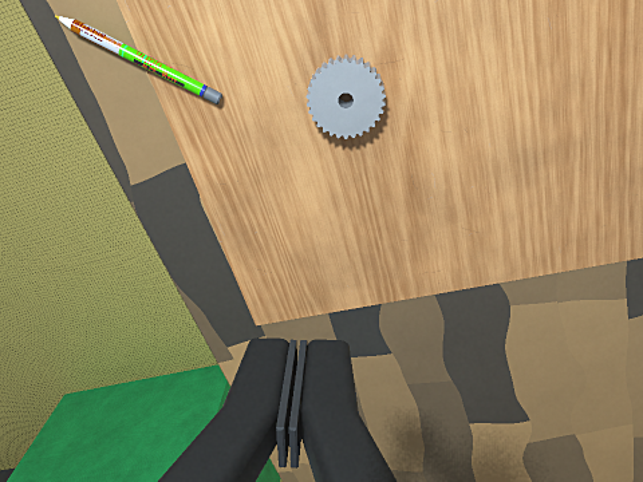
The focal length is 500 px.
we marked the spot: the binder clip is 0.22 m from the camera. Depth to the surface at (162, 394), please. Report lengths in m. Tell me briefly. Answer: About 1.442 m.
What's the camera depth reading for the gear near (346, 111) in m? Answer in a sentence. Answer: It's about 0.321 m away.
